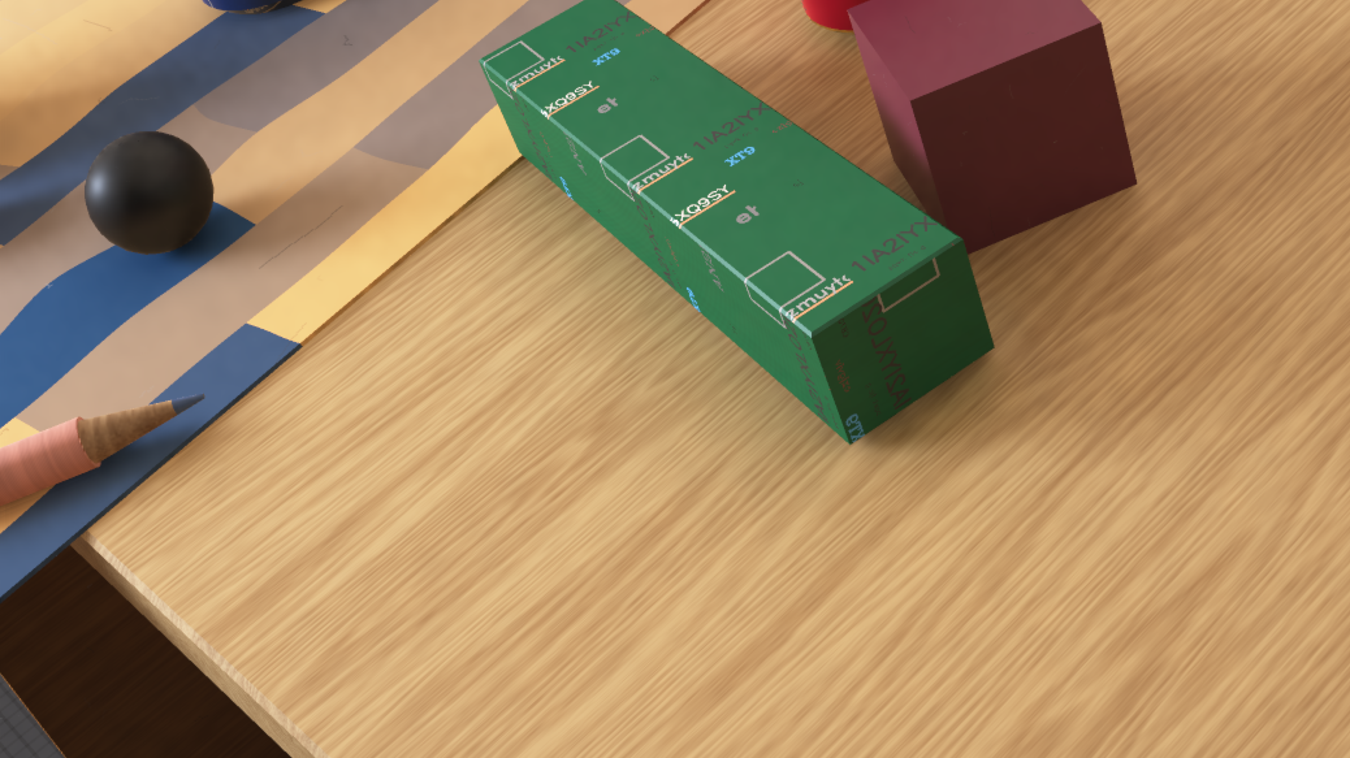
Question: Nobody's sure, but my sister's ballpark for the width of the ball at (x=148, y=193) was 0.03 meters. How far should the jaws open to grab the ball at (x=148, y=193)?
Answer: 0.039 meters

